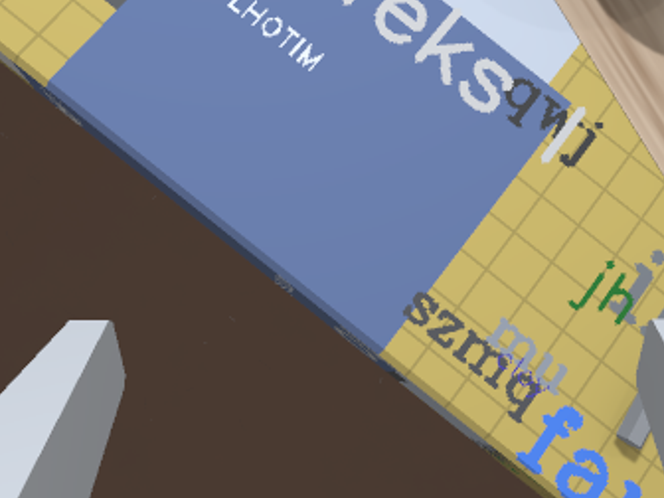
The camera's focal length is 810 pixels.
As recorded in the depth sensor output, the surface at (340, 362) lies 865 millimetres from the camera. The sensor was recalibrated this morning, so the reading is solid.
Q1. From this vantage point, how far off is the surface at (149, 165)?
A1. about 225 millimetres

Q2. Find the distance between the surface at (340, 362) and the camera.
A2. 865 millimetres

